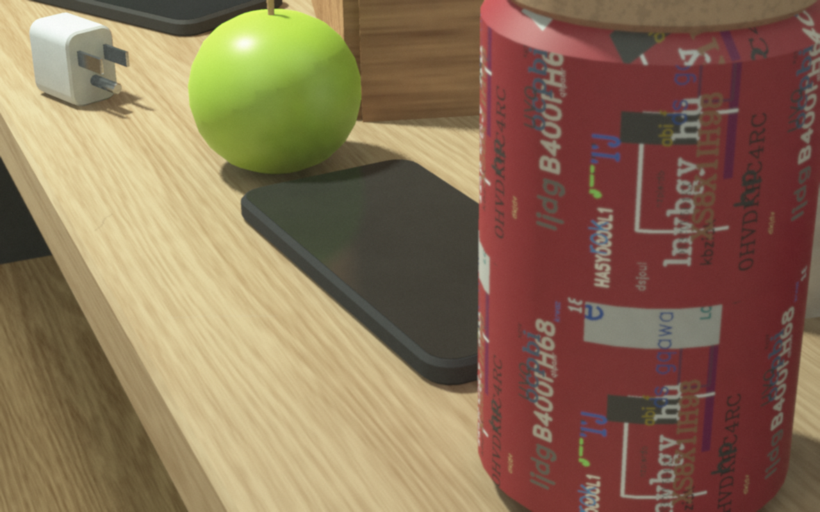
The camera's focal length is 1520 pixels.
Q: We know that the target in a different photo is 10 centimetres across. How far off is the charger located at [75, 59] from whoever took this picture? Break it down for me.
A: Actual size ≈ 3.7 cm
Opposite edges: (31, 45), (115, 74)
Size in the image = √((115 − 31)² + (74 − 45)²) = 89 px
Depth = focal length × actual size / size in the image = 1520 × 3.7 / 89 = 63.2 cm
